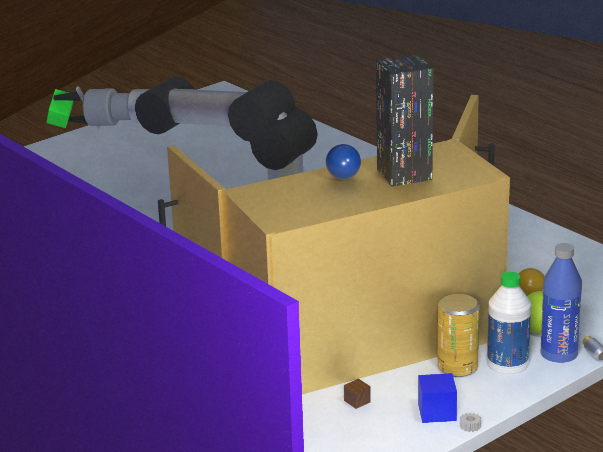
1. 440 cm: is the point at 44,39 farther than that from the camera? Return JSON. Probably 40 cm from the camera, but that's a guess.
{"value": true}
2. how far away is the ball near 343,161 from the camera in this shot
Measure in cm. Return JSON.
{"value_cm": 247}
